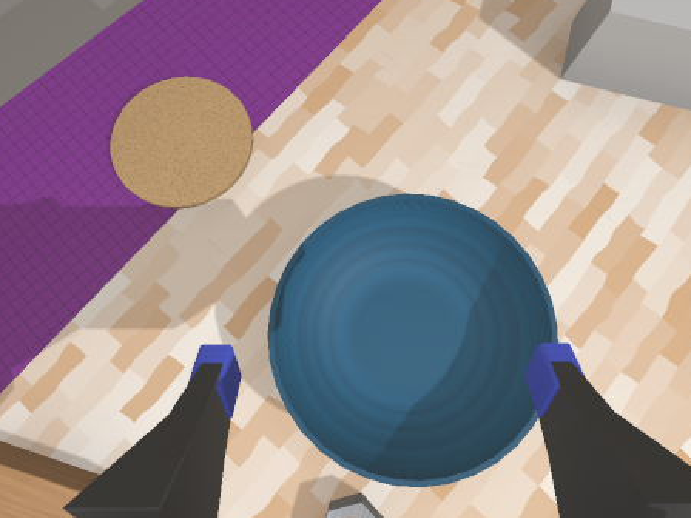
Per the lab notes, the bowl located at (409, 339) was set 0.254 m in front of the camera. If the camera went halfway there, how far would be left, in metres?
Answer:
0.127 m
